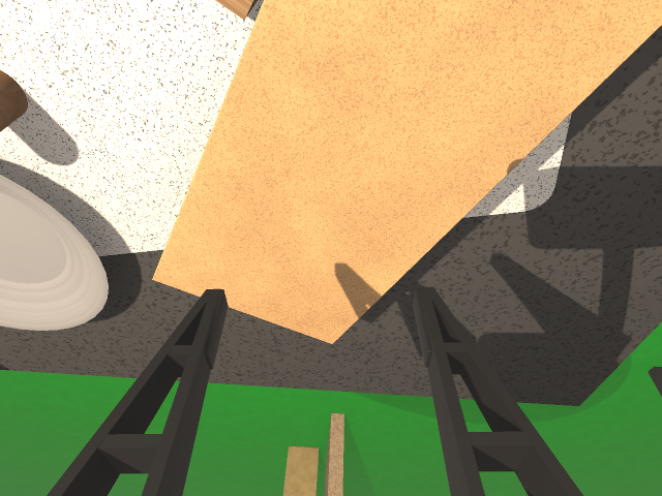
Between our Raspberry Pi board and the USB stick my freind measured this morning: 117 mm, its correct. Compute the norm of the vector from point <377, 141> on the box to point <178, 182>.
151 mm
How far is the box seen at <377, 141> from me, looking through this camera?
185 mm
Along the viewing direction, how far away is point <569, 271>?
319 mm
